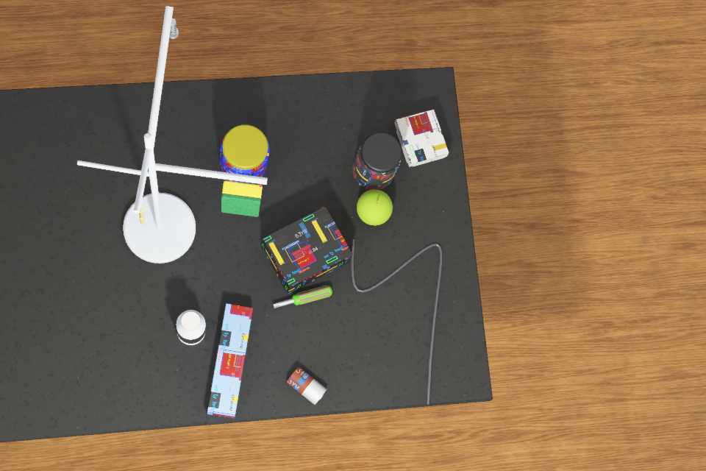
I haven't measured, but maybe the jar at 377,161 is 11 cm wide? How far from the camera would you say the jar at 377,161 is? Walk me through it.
Real size ≈ 7.0 cm
Edge pixels: (358, 151), (395, 170)
Size in pixels = √((395 - 358)² + (170 - 151)²) = 42 px
Focal length ≈ 1320 px
Depth = focal length × real size / size in pixels = 1320 × 7.0 / 42 = 220.0 cm
